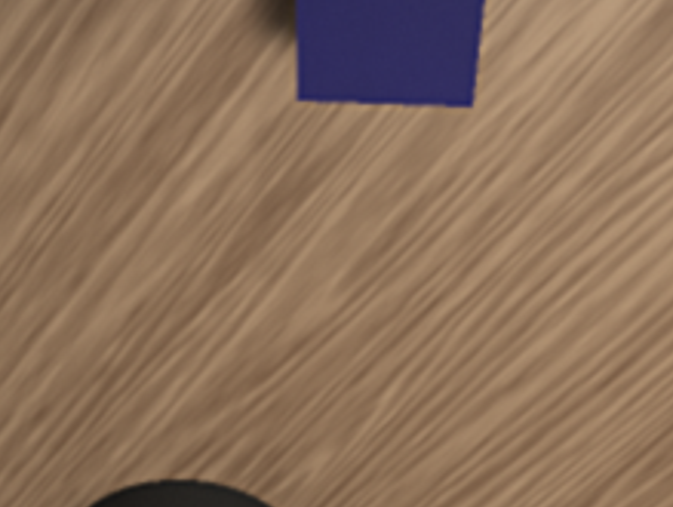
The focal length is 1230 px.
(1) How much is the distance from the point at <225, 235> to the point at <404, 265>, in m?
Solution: 0.057 m
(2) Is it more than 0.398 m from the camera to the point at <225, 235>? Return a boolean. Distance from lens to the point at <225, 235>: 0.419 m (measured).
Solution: True
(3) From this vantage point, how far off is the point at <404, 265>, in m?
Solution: 0.427 m
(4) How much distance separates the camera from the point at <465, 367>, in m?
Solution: 0.455 m
